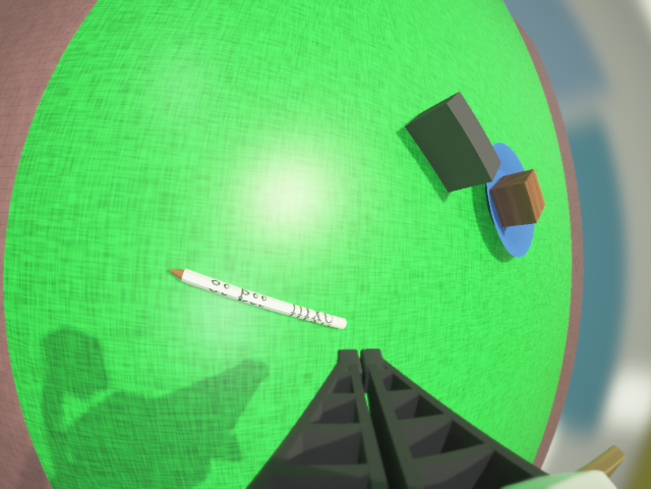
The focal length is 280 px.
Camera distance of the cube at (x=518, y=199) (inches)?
10.4
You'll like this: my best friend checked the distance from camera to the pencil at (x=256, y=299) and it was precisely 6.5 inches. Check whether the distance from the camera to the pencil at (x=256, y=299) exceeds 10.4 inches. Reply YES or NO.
NO
